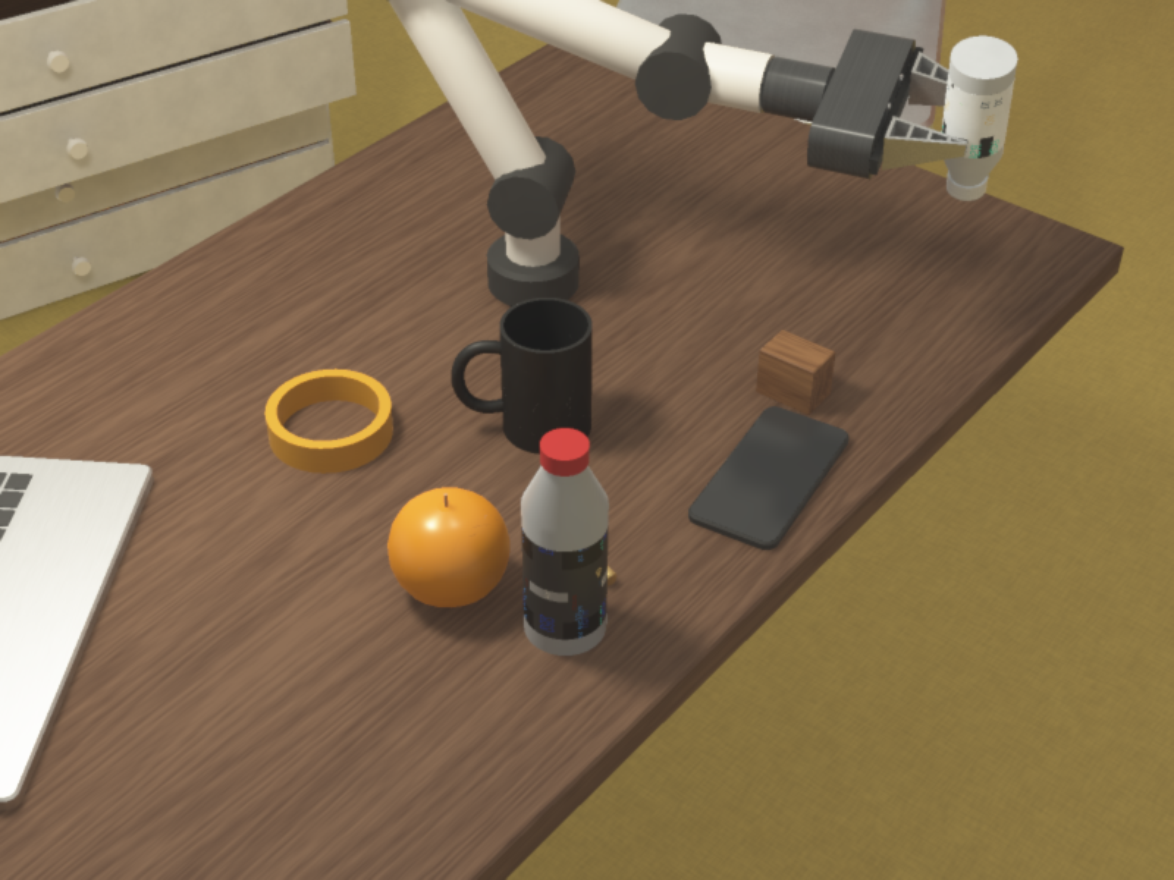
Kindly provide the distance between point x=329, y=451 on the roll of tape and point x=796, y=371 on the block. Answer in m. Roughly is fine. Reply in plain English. ~0.4 m
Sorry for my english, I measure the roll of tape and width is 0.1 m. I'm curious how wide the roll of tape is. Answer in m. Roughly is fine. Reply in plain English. Using the given value, 0.1 m.
